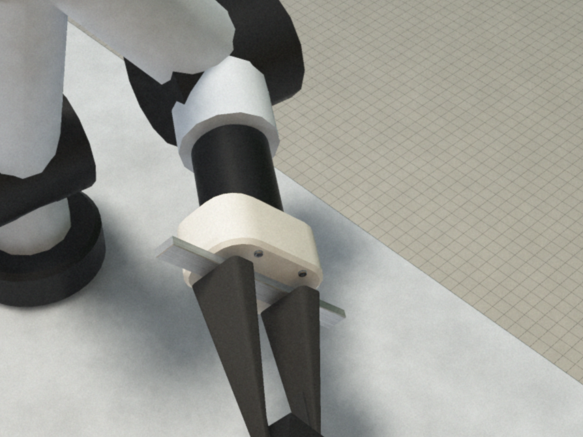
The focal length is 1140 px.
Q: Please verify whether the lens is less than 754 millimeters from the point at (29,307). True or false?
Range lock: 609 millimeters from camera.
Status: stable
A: true
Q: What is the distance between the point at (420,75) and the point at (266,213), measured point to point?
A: 1102 millimeters
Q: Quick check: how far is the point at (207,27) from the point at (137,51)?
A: 33 millimeters
